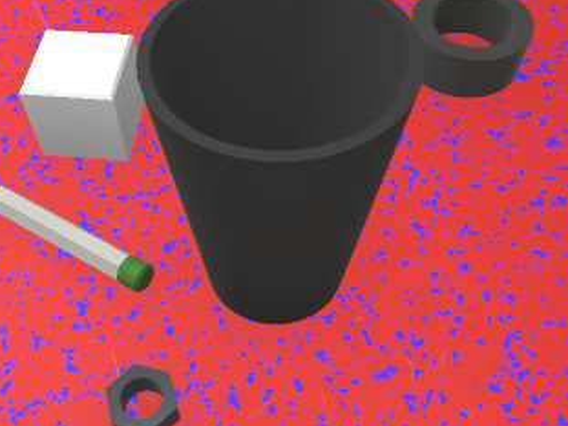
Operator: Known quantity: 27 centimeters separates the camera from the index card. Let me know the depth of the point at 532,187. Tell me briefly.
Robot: Close to 25.4 centimeters.
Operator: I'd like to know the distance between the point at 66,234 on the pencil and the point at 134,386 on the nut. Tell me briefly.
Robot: approx 6 centimeters
